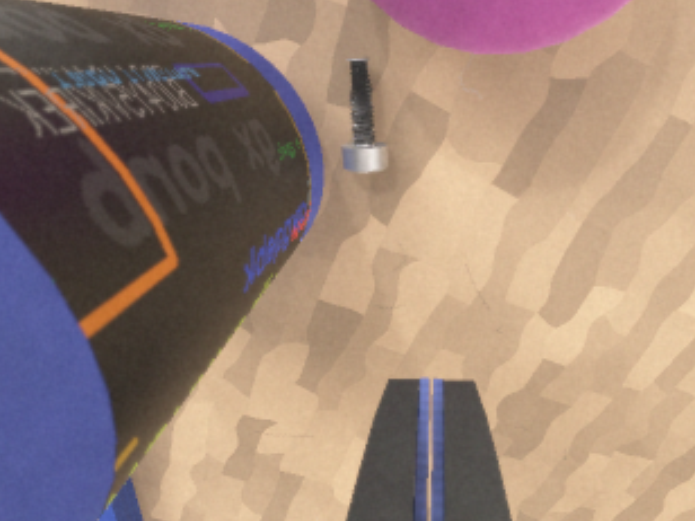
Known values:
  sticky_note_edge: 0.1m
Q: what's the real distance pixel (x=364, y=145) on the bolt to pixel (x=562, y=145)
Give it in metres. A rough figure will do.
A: 0.05
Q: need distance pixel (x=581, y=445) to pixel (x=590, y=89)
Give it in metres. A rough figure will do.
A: 0.12
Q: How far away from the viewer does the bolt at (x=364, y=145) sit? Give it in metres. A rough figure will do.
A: 0.12
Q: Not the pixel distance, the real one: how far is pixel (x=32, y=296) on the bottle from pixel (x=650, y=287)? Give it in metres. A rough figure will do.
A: 0.14
